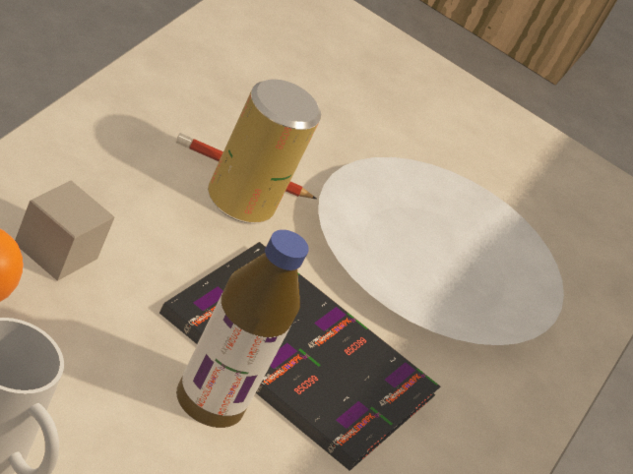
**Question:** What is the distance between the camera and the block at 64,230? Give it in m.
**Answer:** 1.4

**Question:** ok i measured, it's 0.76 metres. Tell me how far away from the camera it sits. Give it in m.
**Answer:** 0.76

